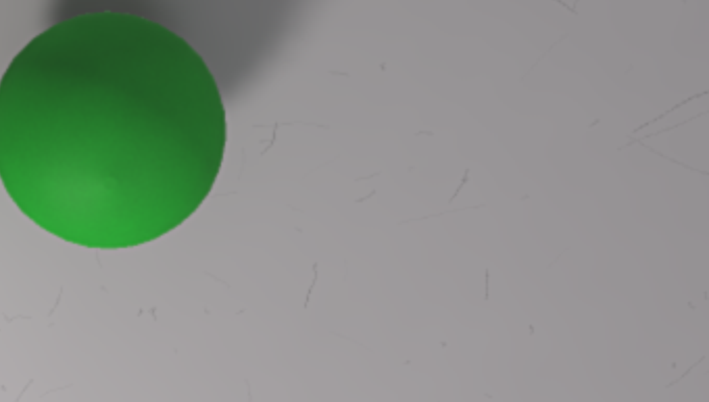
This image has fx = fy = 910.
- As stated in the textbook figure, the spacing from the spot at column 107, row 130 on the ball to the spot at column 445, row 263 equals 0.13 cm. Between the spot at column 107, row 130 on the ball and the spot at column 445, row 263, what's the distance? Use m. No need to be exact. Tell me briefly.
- I think there's been a mix-up: it looks like 0.13 m, not 0.13 cm.
